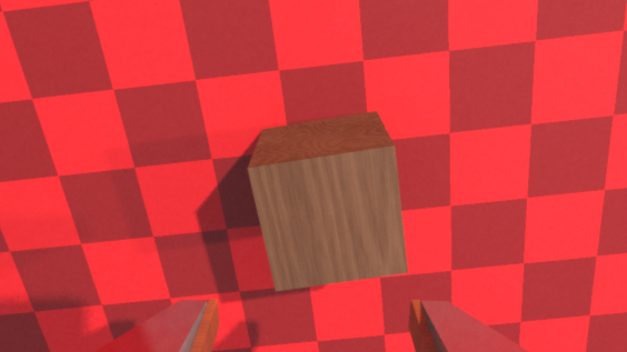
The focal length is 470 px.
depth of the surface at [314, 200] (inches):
6
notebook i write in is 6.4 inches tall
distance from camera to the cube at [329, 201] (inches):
6
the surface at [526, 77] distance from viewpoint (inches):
7
